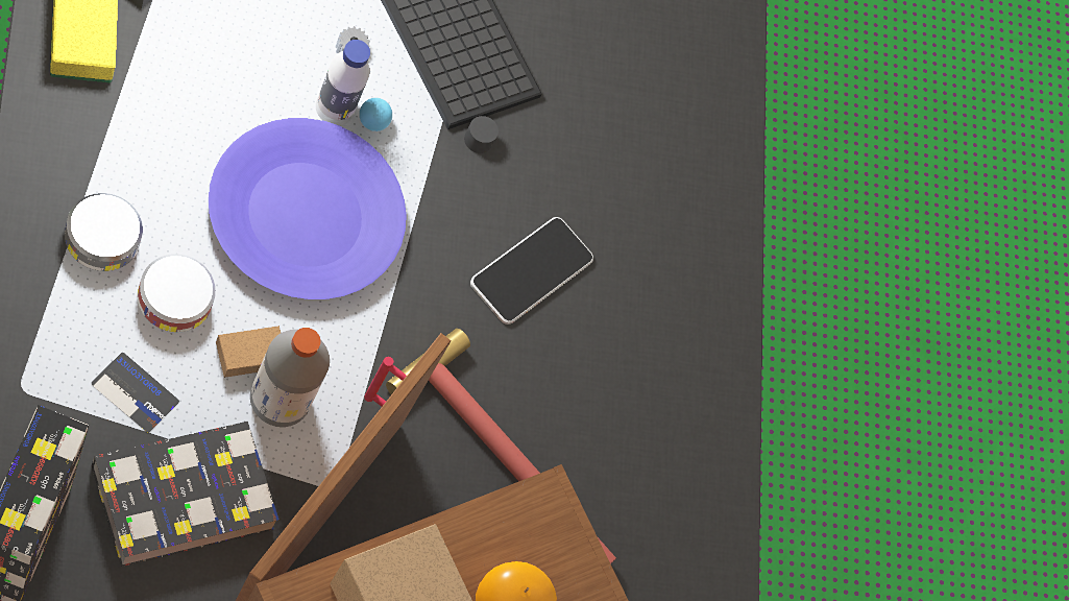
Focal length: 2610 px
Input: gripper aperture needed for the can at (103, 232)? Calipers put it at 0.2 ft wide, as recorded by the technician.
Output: 0.2 ft
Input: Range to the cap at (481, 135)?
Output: Around 7.6 ft
